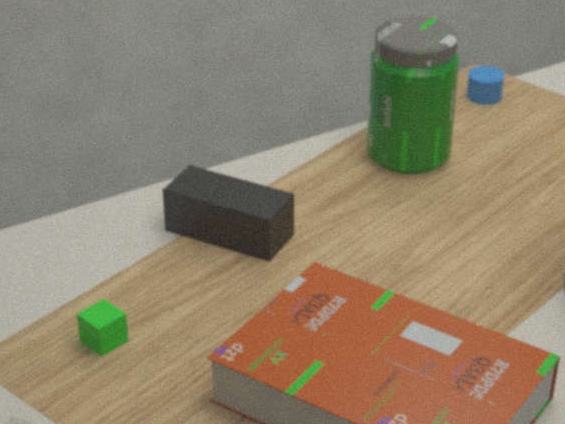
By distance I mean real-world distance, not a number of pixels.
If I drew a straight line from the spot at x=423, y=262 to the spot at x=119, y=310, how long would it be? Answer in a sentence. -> I'd say 22.5cm.
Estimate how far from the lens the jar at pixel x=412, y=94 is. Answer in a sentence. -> That's 95.7cm.
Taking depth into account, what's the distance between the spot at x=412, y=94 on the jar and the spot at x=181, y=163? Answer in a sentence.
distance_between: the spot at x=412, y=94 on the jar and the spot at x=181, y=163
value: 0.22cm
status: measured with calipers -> 0.22cm can't be right. It looks like about 49.1cm.
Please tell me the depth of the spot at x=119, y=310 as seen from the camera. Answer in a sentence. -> It's roughly 81.6cm from the lens.
